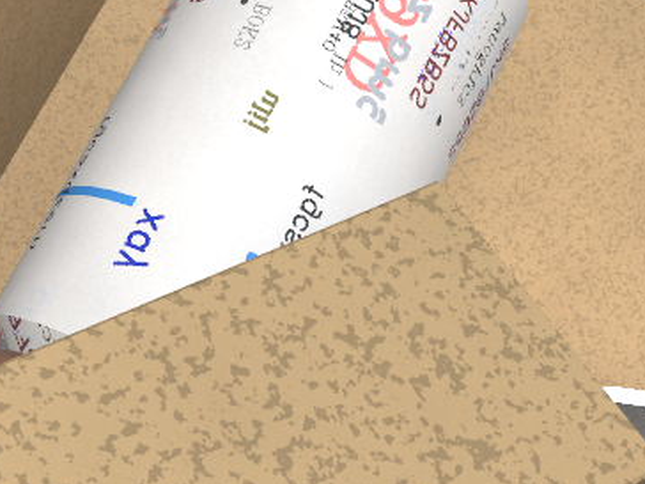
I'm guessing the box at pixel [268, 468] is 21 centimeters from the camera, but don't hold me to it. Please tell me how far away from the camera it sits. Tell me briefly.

24.3 centimeters, roughly.

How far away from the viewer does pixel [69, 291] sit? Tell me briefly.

Depth: 29.7 centimeters.

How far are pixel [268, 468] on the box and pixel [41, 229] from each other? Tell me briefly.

Straight line: 9.5 centimeters.

